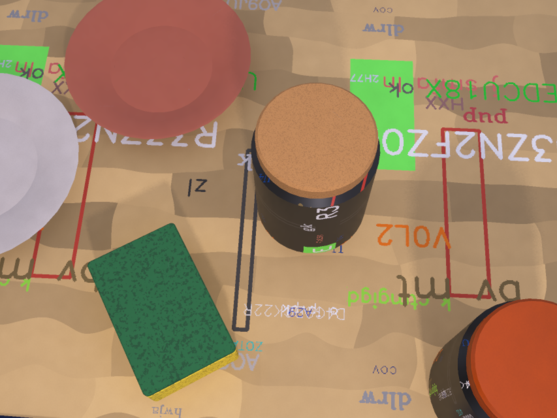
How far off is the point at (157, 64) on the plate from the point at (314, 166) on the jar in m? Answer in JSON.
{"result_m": 0.239}

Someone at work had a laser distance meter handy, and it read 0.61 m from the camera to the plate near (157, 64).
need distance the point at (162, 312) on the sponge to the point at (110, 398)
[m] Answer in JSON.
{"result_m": 0.08}

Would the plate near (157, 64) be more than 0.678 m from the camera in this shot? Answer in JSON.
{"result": false}

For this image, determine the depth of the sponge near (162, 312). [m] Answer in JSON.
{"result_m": 0.491}

